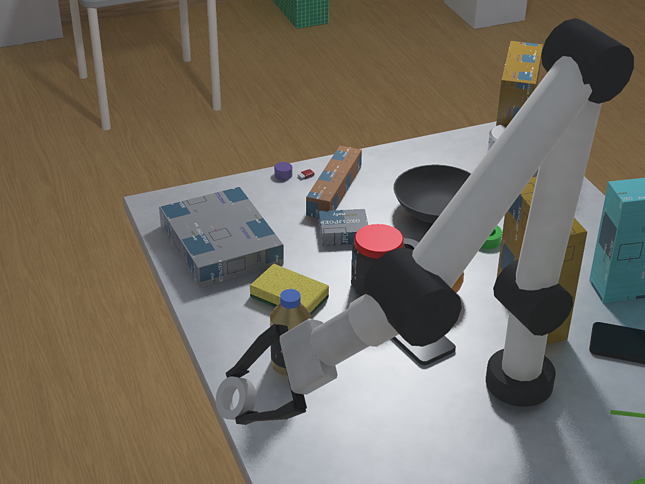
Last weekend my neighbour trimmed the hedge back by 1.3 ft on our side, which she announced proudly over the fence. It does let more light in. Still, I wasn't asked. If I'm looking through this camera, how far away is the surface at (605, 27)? Approx. 14.3 ft.
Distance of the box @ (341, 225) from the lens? Approx. 6.5 ft.
